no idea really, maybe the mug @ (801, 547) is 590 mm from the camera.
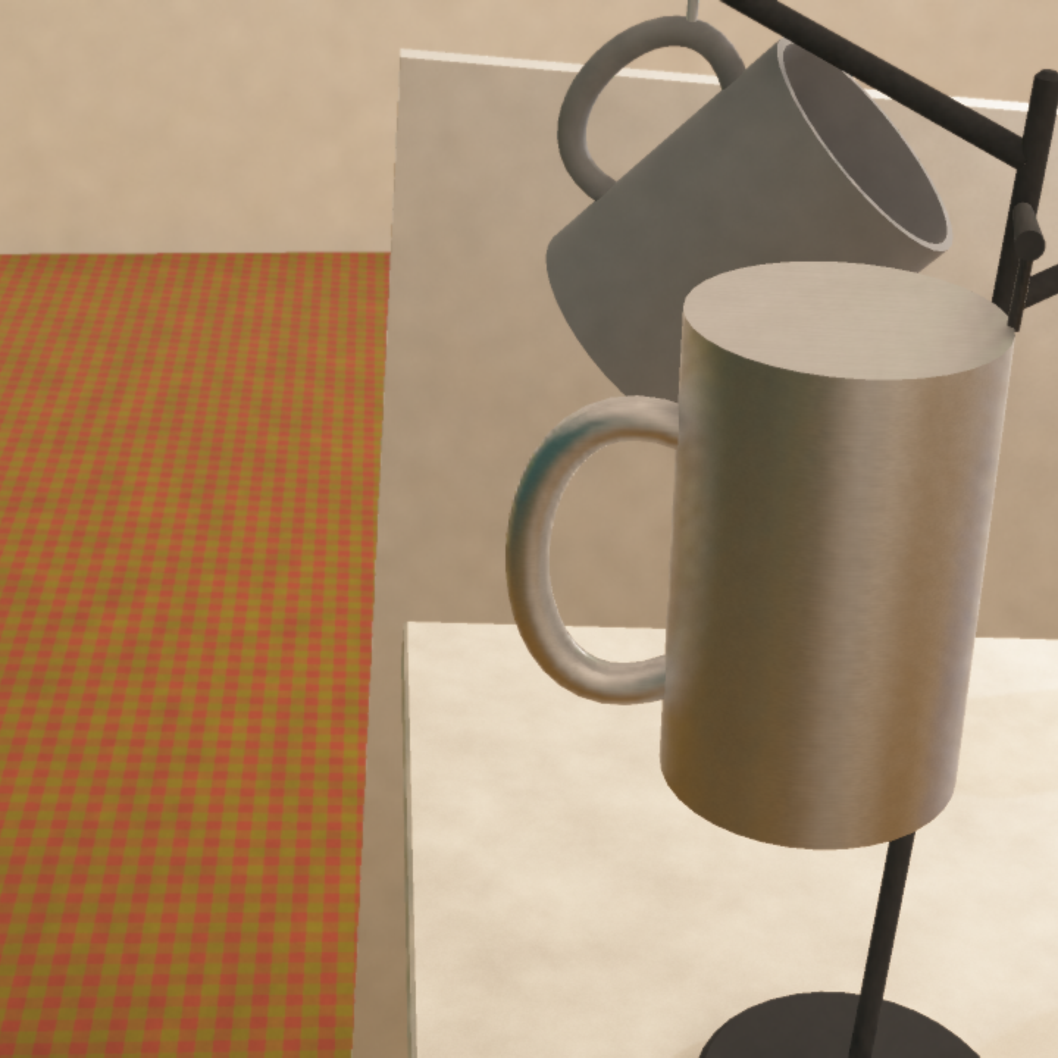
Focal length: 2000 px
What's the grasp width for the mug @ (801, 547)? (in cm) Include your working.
Depth ≈ 43.4 cm
Opposite edges: (510, 514), (982, 576)
Size in the image = √((982 - 510)² + (576 - 514)²) = 476 px
Physical size = depth × size in the image / focal length = 43.4 × 476 / 2000 = 10.3 cm
